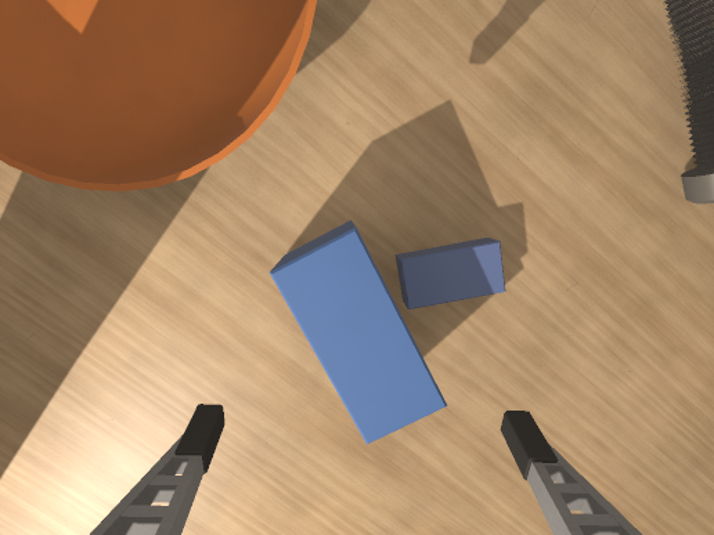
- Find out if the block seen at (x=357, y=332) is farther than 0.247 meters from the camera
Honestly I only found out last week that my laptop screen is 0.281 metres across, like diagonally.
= no
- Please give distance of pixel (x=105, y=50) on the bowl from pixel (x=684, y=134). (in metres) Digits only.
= 0.304
